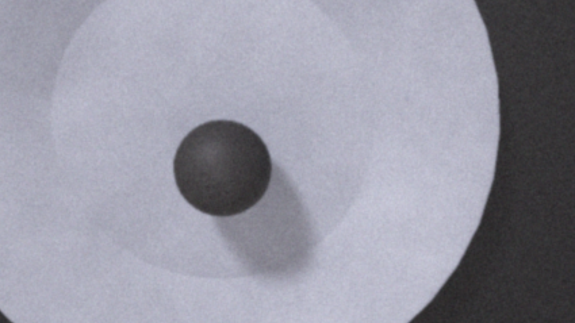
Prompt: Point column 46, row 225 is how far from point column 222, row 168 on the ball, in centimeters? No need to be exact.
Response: 10 centimeters.

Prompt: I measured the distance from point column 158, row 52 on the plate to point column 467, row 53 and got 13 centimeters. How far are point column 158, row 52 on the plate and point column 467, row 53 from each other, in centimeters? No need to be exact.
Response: 13 centimeters.

